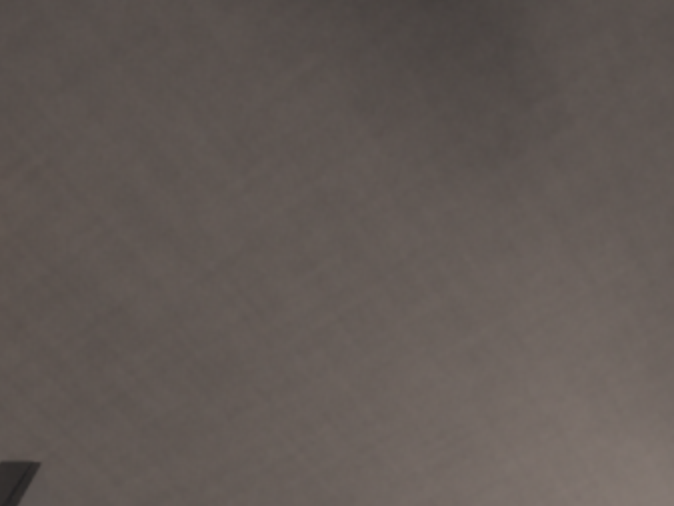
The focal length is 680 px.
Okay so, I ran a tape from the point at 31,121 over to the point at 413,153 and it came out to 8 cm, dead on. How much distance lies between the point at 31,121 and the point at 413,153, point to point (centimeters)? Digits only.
8
